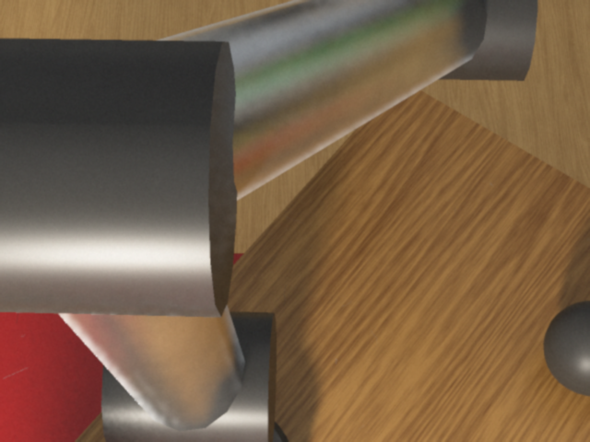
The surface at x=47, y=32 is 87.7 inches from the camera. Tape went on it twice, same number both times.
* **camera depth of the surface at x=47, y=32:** 87.7 inches.
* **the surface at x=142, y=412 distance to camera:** 22.9 inches.
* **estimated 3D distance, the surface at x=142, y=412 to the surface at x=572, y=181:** 20.5 inches.
